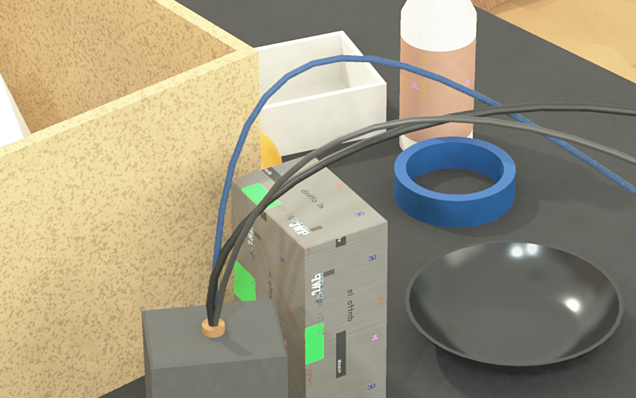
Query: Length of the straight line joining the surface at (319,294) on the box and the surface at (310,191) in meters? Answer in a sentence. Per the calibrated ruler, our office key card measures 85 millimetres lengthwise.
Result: They're about 0.07 m apart.
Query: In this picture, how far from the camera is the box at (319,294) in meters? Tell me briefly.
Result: Maybe 1.65 m.
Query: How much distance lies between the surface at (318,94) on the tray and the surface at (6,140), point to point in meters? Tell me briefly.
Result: approx 0.39 m
